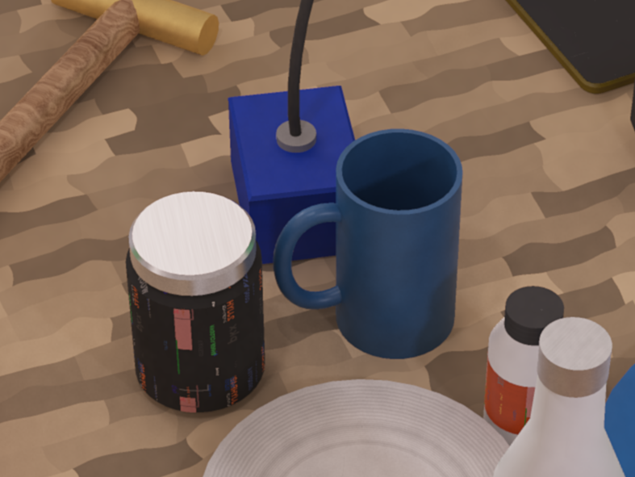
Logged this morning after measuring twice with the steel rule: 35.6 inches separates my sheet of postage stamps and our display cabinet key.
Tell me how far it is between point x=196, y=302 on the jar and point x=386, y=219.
Roughly 4.2 inches
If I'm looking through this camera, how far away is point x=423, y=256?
Roughly 46.8 inches
